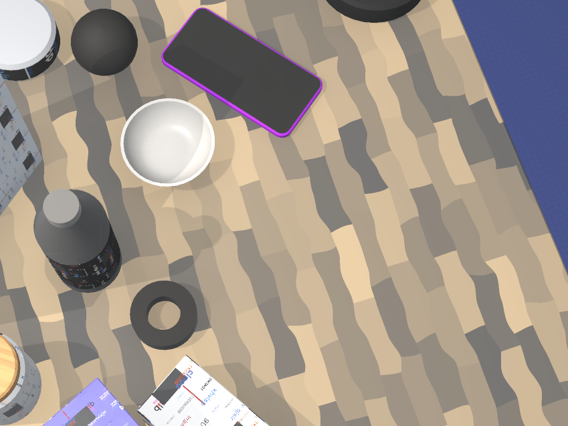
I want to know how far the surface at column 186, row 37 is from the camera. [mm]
1173 mm
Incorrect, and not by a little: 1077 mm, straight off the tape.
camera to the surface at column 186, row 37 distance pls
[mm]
1077 mm
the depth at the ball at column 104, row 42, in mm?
1018 mm
